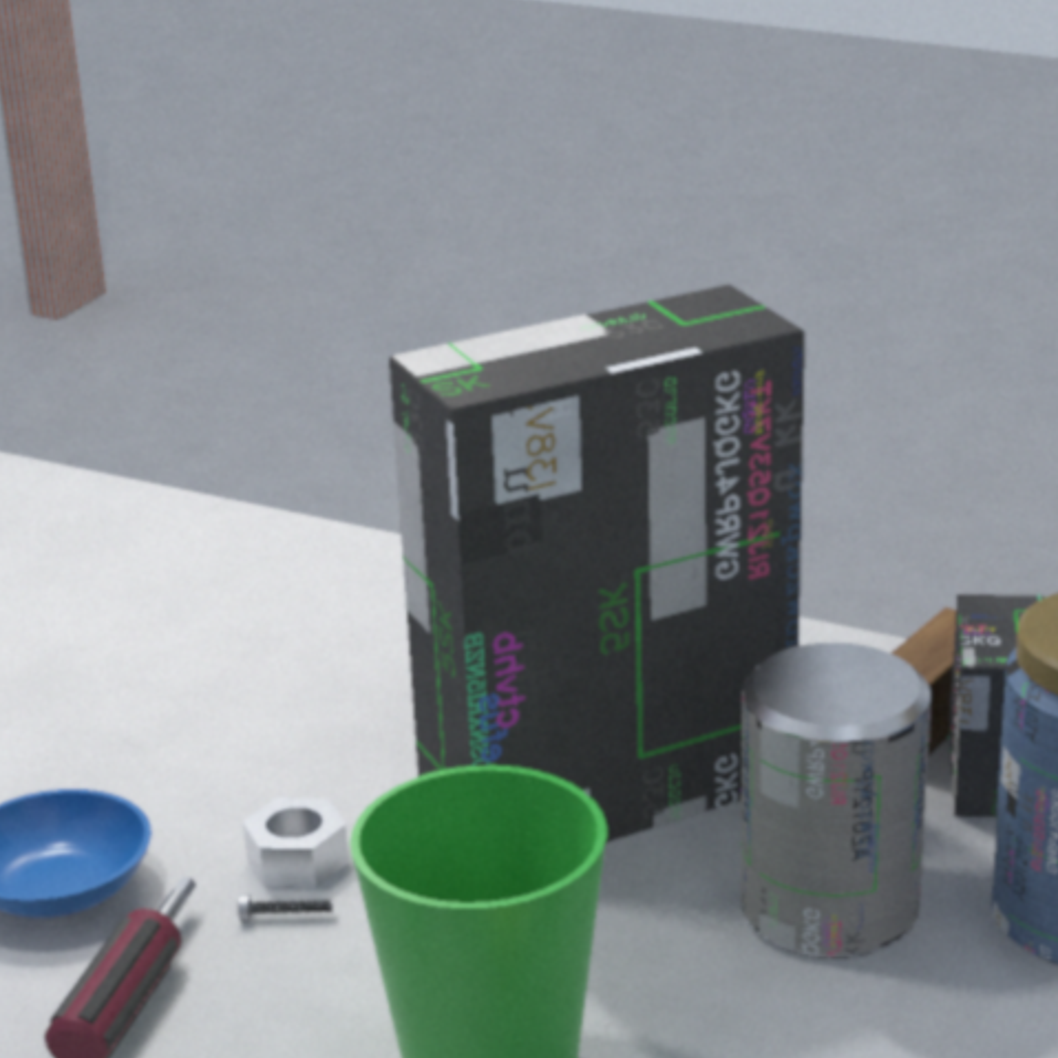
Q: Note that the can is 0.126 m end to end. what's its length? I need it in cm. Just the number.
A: 12.6
